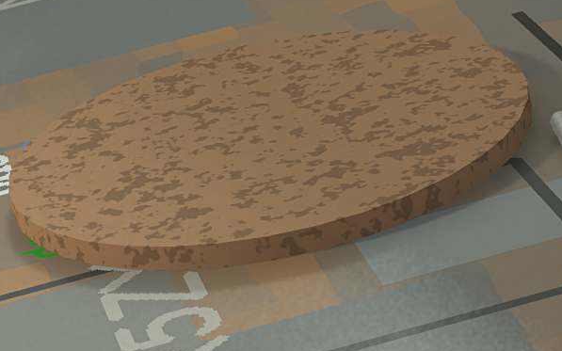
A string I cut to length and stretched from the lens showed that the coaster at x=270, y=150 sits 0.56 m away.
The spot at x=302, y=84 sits 0.594 m from the camera.
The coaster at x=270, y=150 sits 0.56 m from the camera.
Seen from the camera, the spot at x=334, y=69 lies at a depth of 0.599 m.
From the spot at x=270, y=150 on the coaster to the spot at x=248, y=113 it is 0.025 m.
